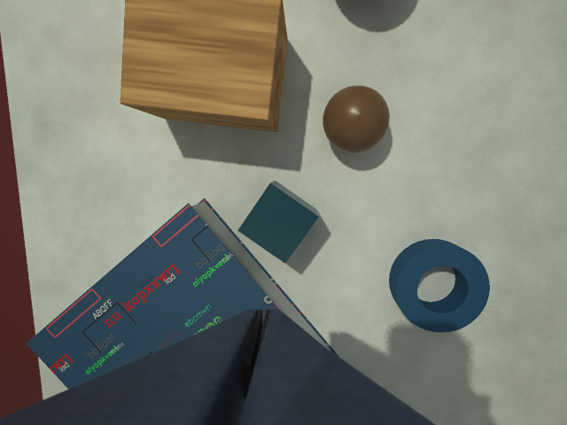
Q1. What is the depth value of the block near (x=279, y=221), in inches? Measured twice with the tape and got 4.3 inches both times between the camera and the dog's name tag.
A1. 8

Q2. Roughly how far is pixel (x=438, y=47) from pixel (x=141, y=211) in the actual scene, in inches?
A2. 9

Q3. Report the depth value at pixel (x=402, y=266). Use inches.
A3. 8.7

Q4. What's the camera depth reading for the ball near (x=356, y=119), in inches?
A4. 7.4

